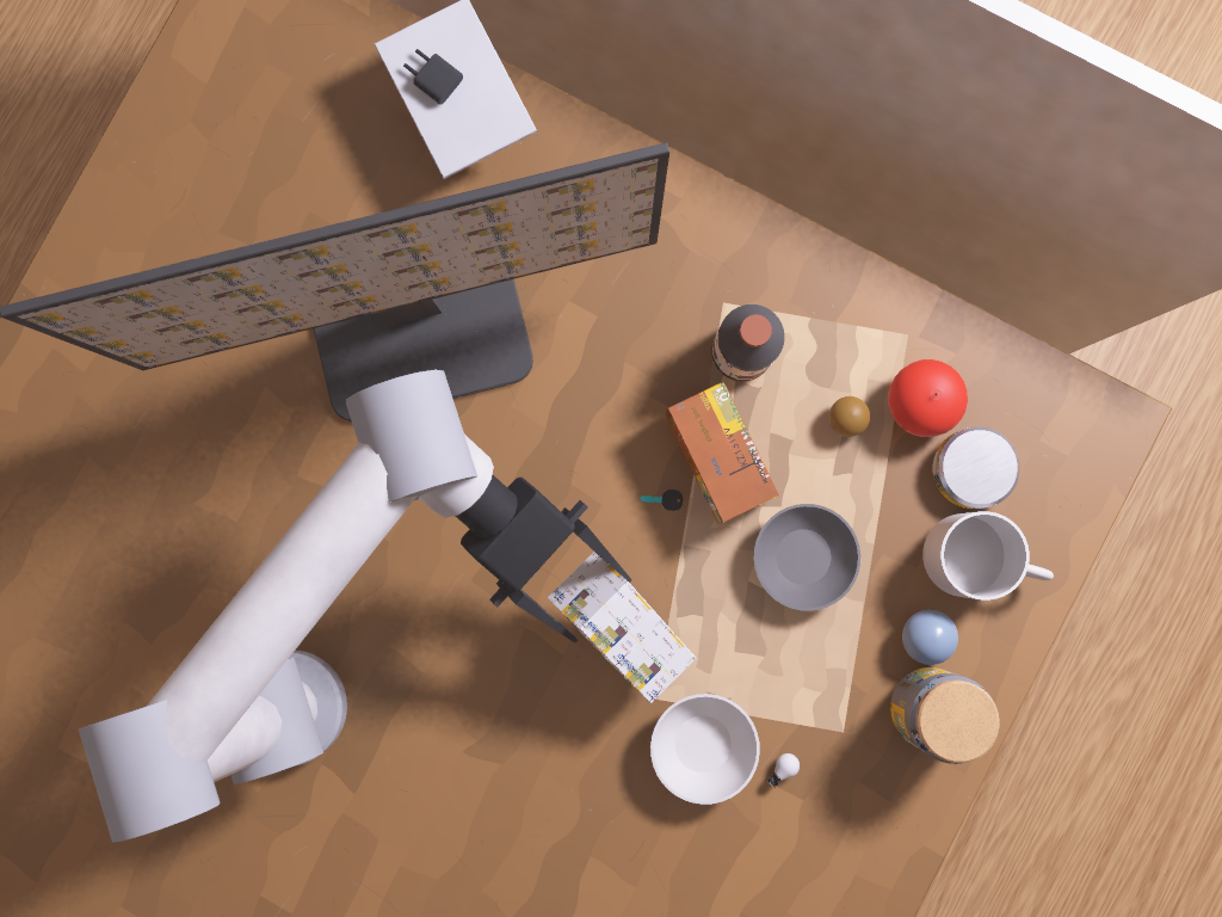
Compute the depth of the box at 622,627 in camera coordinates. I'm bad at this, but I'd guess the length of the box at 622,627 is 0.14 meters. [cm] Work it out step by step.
Real size ≈ 14.7 cm
Edge pixels: (572, 573), (674, 680)
Apparent size = √((674 − 572)² + (680 − 573)²) = 148 px
Focal length ≈ 1400 px
Depth = focal length × real size / apparent size = 1400 × 14.7 / 148 = 139.1 cm
